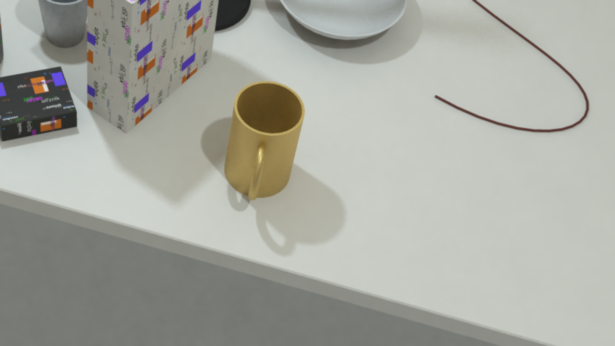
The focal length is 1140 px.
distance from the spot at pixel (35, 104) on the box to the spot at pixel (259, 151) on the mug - 0.28 meters
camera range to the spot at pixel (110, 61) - 1.26 meters
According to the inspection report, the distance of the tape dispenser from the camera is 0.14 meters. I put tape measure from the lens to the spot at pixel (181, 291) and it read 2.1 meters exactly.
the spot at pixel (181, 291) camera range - 2.1 meters
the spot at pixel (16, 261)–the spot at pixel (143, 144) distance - 0.87 meters
